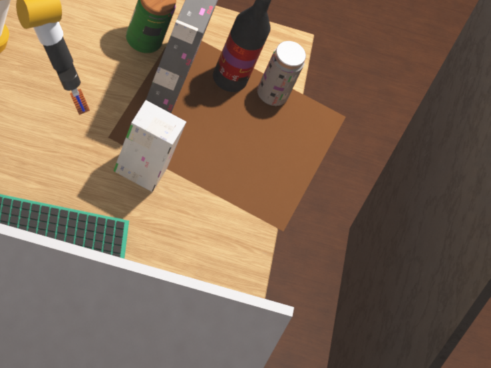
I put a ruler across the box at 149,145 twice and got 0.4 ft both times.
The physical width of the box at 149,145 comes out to 0.4 ft.
